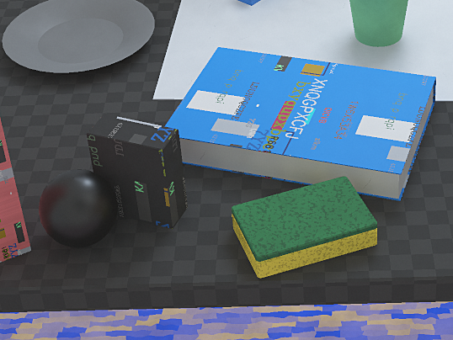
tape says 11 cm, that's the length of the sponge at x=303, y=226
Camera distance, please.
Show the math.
Real size = 11.0 cm (given)
Edges: (241, 243), (366, 207)
Size in pixels = √((366 − 241)² + (243 − 207)²) = 130 px
Focal length ≈ 1100 px
Depth = focal length × real size / size in pixels = 1100 × 11.0 / 130 = 93.1 cm
